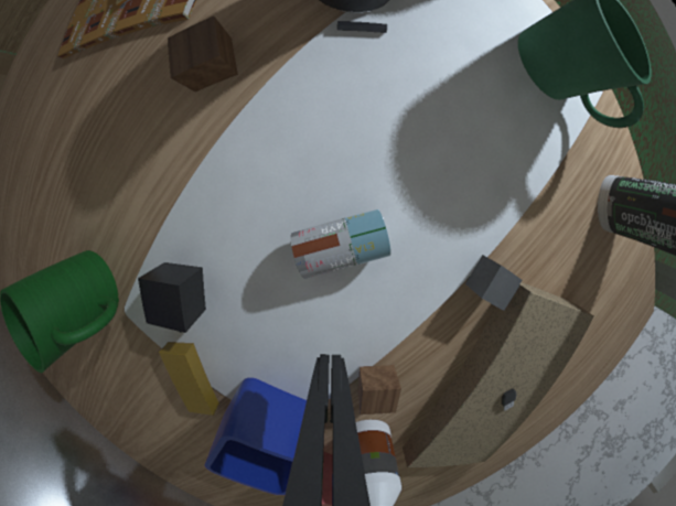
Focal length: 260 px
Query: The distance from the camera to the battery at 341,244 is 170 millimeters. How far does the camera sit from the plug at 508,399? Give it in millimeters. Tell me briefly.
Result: 210 millimeters from the camera.
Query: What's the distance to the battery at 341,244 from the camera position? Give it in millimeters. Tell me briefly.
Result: It's 170 millimeters away.
